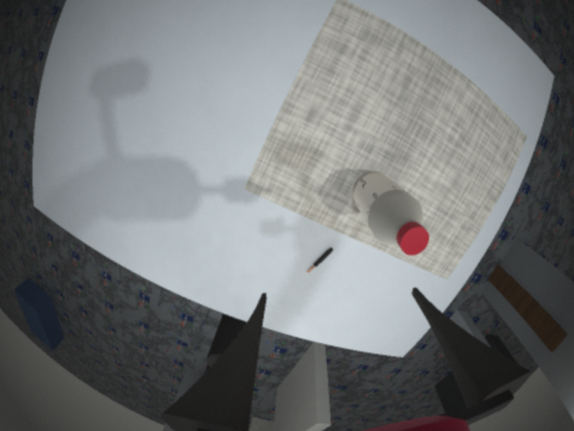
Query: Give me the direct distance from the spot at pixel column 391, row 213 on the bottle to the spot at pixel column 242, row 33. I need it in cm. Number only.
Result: 31
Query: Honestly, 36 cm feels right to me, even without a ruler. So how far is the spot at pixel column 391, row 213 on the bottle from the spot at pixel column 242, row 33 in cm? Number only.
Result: 31
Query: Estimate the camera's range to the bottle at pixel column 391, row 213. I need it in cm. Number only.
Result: 24
